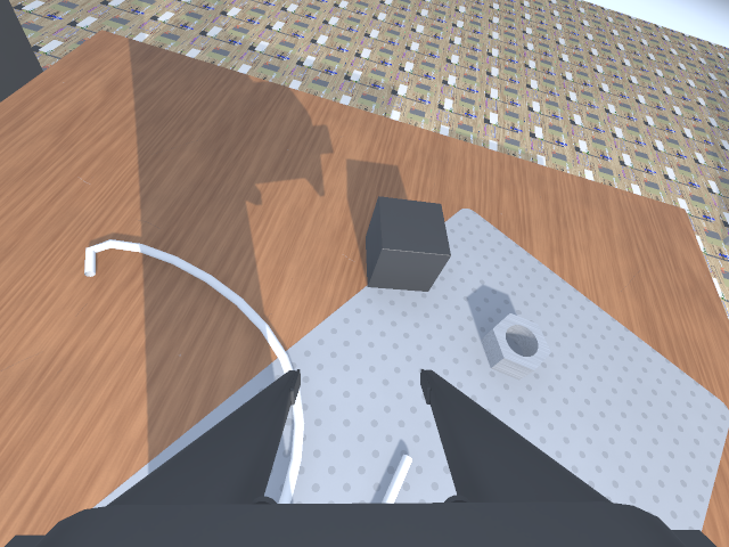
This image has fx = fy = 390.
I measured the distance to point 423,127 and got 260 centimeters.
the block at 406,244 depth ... 35.4 centimeters
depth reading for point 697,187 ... 285.1 centimeters
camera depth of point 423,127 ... 260 centimeters
